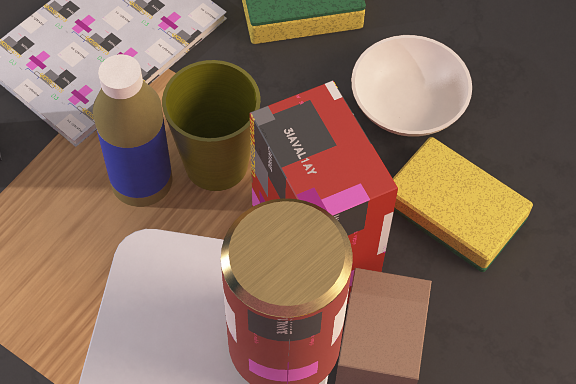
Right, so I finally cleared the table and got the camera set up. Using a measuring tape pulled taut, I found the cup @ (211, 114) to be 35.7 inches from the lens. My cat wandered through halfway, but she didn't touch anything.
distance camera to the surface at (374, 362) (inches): 30
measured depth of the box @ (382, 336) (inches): 30.4
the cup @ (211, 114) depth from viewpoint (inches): 35.7
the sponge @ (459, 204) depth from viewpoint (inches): 34.6
